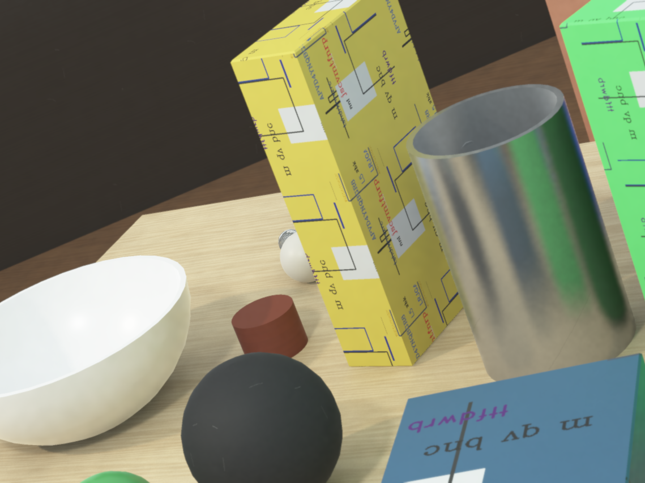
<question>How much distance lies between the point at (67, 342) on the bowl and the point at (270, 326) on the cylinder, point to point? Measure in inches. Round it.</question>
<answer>~5 inches</answer>
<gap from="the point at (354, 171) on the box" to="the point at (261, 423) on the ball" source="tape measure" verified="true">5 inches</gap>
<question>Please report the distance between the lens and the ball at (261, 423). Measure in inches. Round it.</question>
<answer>~25 inches</answer>
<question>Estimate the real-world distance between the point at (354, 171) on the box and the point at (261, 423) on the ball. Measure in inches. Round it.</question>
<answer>5 inches</answer>
